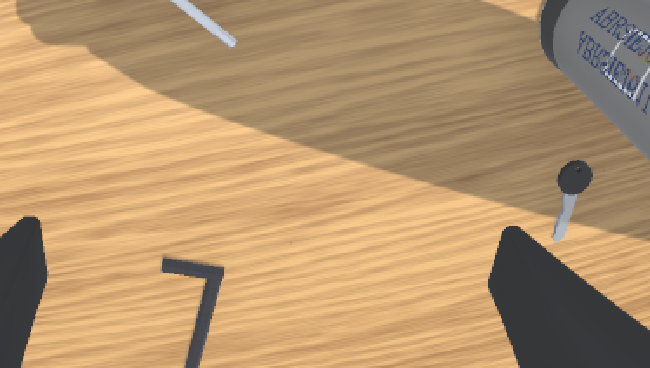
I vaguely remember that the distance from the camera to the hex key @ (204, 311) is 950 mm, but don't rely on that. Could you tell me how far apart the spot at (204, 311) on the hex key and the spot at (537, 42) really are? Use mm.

About 227 mm.

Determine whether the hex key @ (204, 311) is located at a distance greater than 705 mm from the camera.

No.

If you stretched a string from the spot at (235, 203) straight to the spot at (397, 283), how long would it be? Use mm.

About 107 mm.

